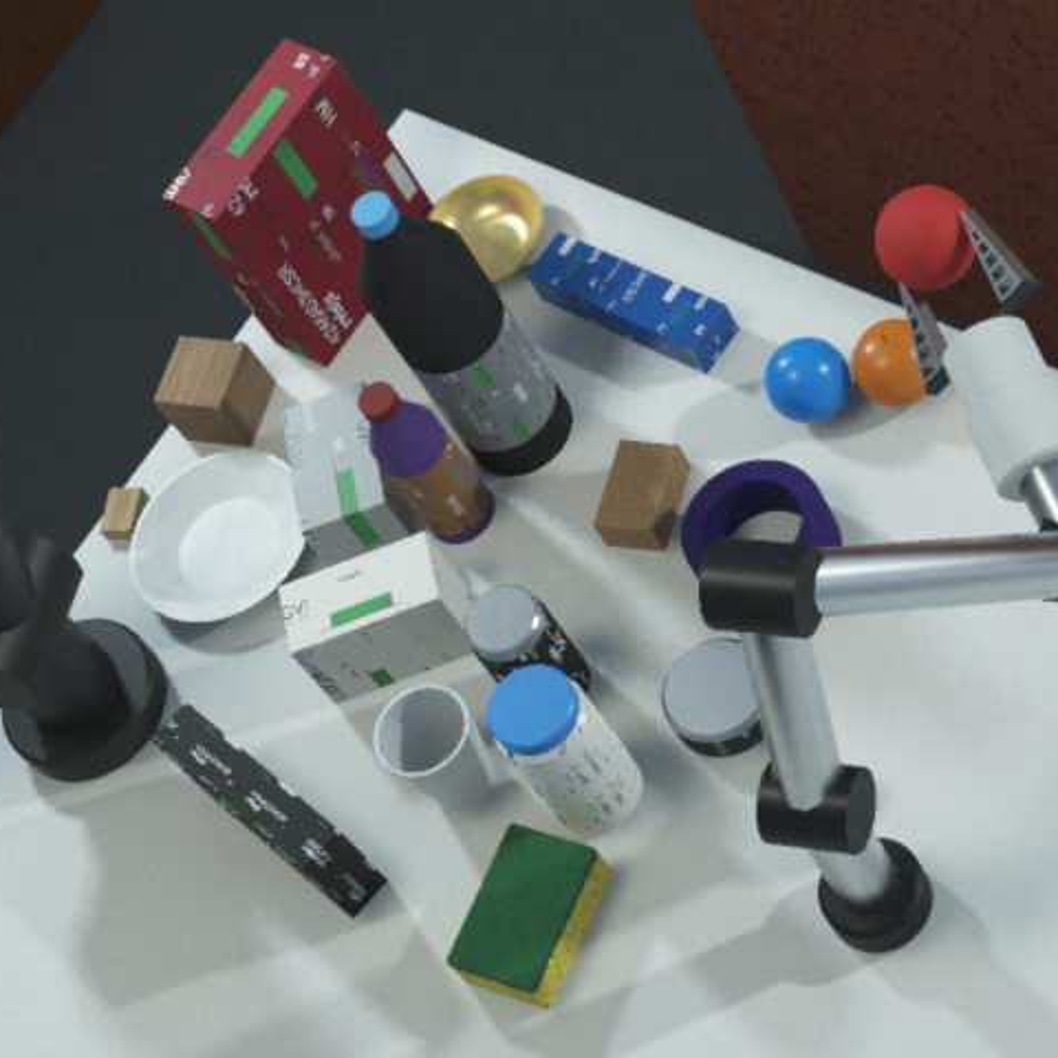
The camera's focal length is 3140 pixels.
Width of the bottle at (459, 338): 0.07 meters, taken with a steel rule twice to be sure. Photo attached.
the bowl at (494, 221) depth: 2.13 meters
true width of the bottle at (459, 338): 0.07 meters
